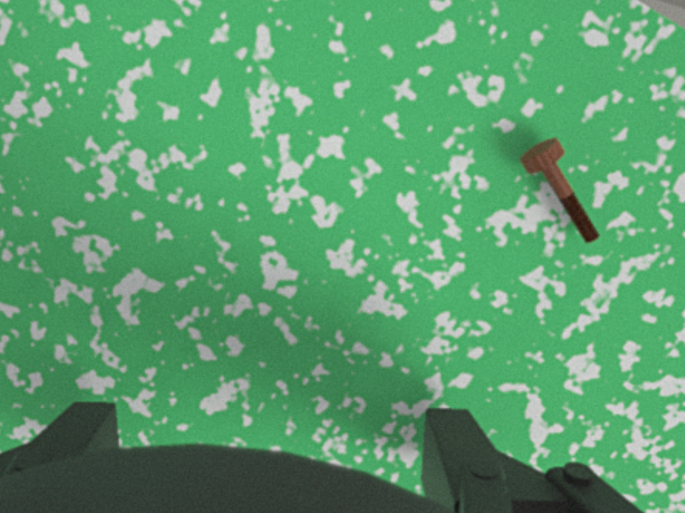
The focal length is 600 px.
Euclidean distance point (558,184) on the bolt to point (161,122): 2.9 inches.
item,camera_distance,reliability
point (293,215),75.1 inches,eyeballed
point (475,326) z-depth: 4.8 inches.
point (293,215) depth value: 4.5 inches.
